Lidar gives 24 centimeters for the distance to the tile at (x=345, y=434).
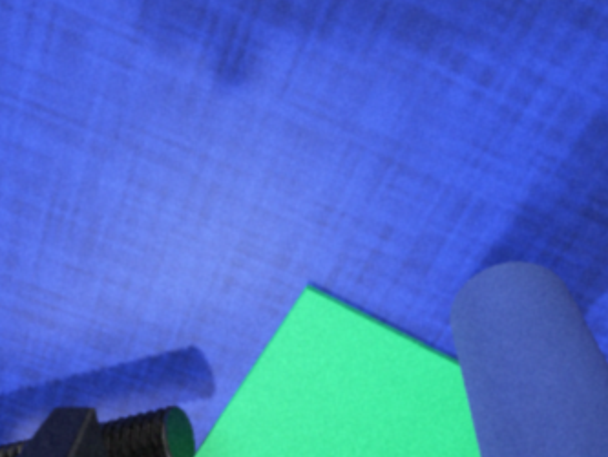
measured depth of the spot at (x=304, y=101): 19 centimeters
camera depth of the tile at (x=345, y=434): 24 centimeters
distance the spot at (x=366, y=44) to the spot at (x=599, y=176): 8 centimeters
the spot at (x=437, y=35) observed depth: 18 centimeters
